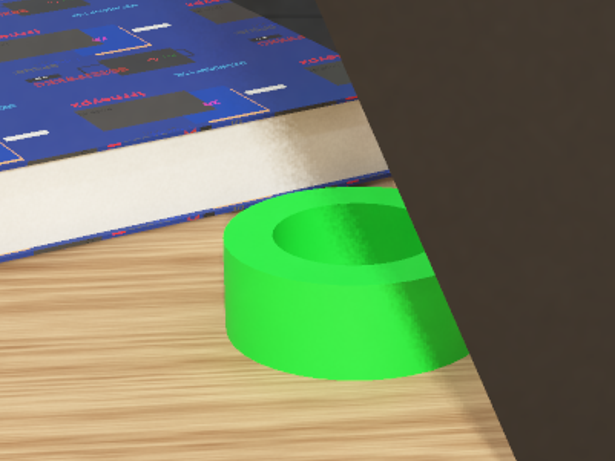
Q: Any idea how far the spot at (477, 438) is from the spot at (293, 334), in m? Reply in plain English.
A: Somewhere around 0.042 m.
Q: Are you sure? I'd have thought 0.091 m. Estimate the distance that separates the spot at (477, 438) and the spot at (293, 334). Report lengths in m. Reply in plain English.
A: approx 0.042 m
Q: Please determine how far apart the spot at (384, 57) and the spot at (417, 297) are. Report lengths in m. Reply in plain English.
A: The distance is about 0.12 m.
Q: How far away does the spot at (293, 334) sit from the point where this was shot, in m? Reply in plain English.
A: Roughly 0.409 m from the viewpoint.
